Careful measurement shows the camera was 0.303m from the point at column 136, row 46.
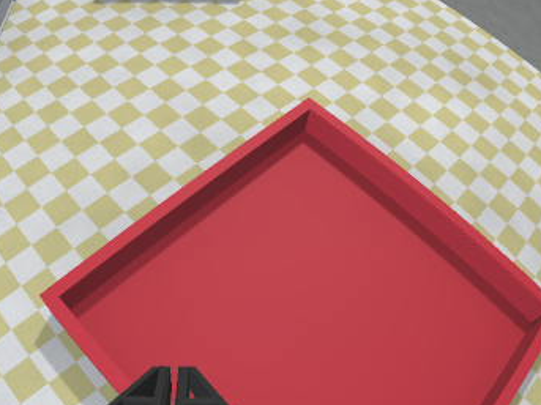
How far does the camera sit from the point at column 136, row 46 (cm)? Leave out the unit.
30.3
